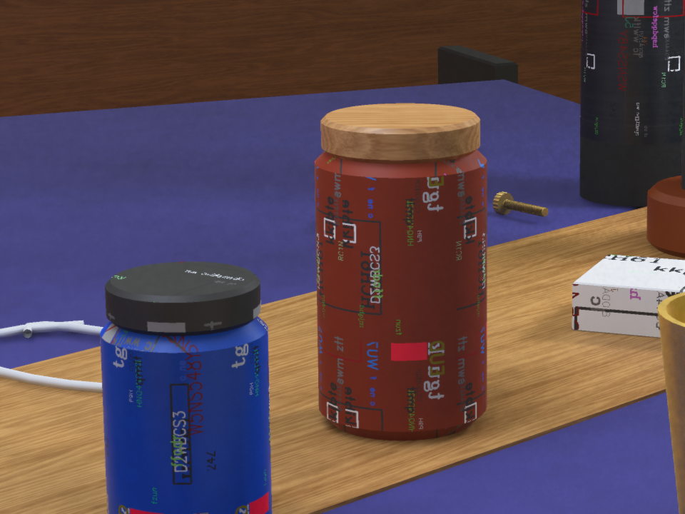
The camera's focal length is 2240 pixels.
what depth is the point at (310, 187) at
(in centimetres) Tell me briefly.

That's 151 cm.

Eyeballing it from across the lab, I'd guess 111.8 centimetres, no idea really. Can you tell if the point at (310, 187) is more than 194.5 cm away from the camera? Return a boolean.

False

